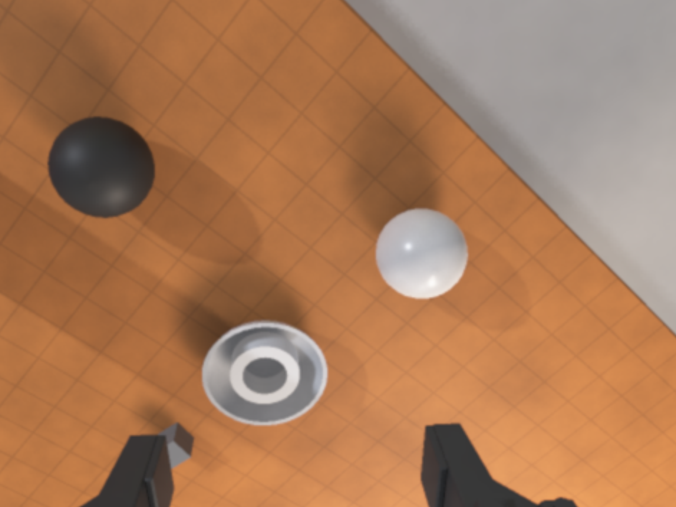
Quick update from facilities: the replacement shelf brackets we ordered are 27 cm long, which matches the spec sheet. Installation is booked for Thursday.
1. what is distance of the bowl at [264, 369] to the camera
38.3 cm
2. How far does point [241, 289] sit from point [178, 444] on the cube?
13.3 cm
